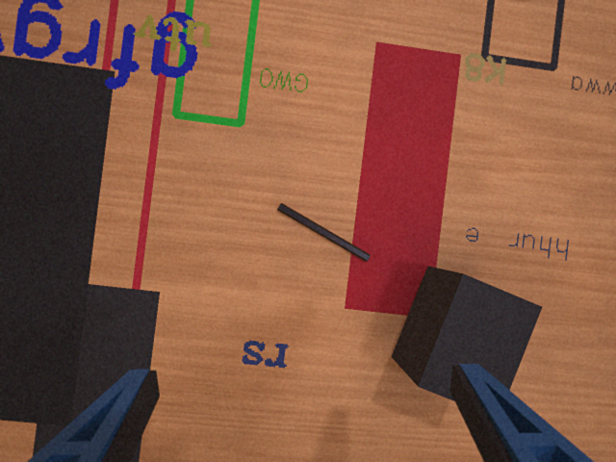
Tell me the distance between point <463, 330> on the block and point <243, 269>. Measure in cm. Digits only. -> 9.4
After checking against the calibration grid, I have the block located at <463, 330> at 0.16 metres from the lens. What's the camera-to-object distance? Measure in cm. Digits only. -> 16
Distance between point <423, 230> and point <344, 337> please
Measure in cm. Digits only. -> 5.9
